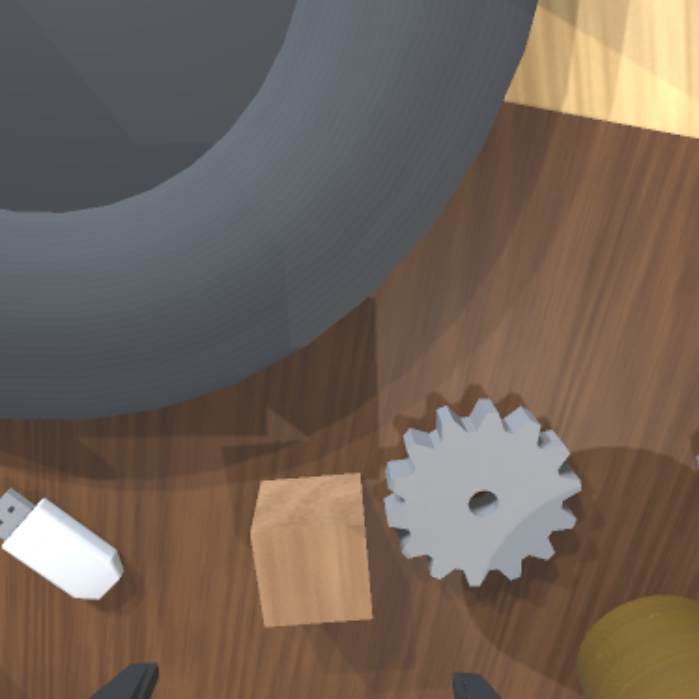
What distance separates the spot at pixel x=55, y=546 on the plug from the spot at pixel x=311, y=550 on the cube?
They're about 0.08 meters apart.
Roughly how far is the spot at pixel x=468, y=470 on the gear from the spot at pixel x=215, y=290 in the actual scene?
Looks like 0.08 meters.
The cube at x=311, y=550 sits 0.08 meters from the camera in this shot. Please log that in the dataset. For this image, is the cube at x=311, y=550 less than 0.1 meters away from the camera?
Yes.
